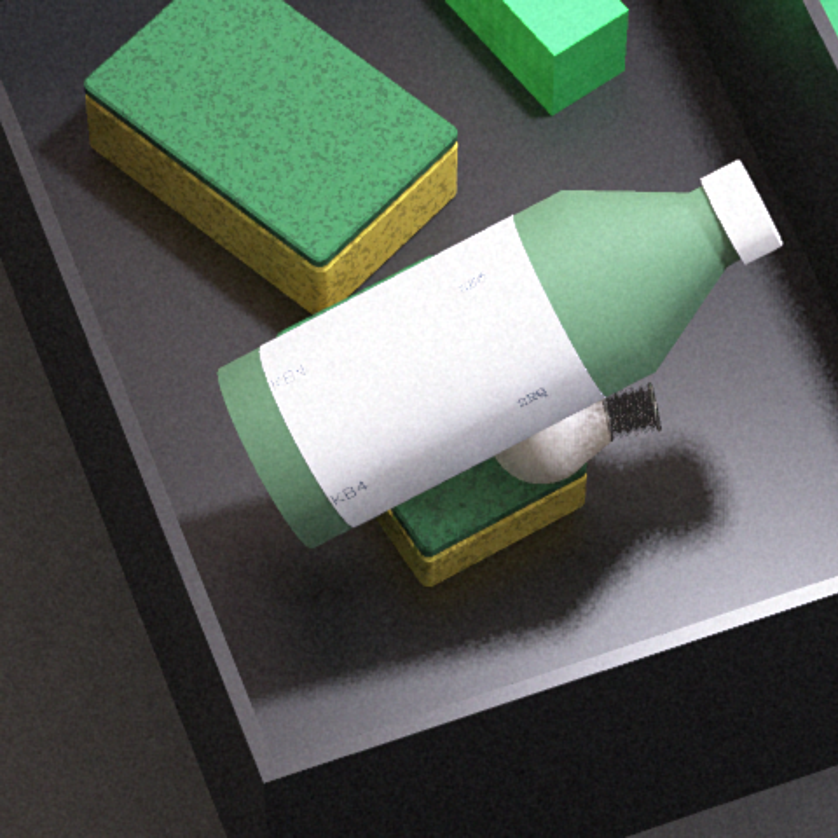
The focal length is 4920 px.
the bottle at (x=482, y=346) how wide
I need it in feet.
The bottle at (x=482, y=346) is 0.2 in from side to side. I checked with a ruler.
Roughly 0.2 ft. The 0.2 in figure must have the wrong number or unit.
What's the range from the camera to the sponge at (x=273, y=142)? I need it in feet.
Roughly 5.4 ft from the viewpoint.
